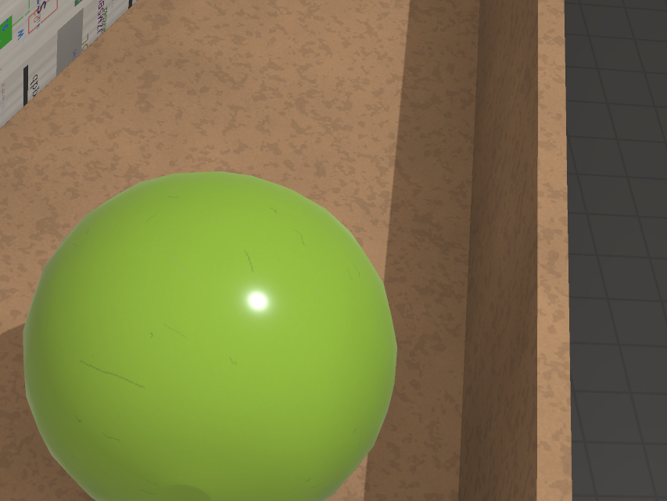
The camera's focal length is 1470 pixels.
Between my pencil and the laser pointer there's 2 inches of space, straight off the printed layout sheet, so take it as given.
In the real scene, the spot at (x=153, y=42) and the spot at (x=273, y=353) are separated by 7 inches, point to point.
